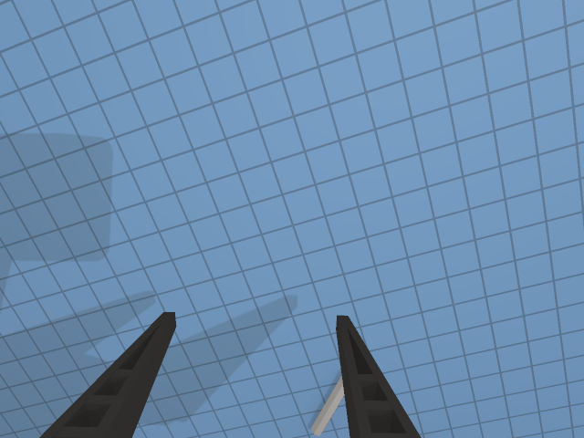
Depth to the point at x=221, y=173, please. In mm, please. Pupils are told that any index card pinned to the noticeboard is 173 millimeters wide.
Approx. 127 millimeters.
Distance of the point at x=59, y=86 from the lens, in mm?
Approx. 121 millimeters.
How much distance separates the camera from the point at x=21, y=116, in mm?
Approx. 124 millimeters.
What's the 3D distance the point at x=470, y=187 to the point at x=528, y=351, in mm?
Approx. 68 millimeters.
